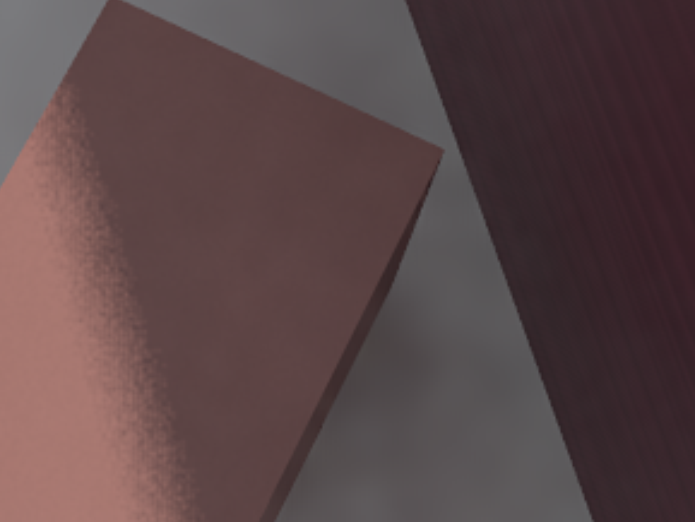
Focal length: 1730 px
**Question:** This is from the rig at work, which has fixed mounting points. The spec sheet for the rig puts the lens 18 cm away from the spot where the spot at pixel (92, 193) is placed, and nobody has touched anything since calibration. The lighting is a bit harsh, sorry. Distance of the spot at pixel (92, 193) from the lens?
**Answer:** Depth: 18 cm.

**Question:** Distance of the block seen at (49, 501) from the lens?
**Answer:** Depth: 16.9 cm.

